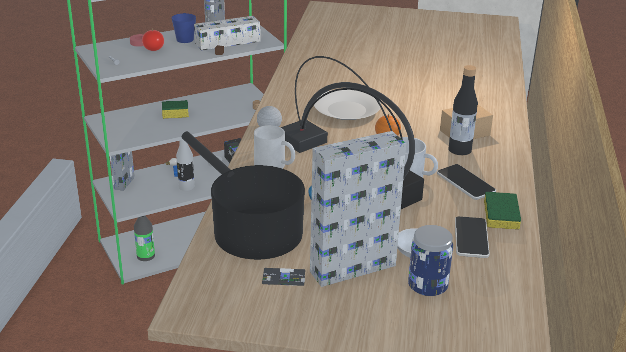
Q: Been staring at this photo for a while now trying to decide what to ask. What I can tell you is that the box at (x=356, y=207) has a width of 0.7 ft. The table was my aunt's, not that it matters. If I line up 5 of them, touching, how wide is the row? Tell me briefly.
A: That would be 3.5 ft.
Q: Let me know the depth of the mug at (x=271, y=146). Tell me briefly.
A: The camera is 8 ft from the mug at (x=271, y=146).
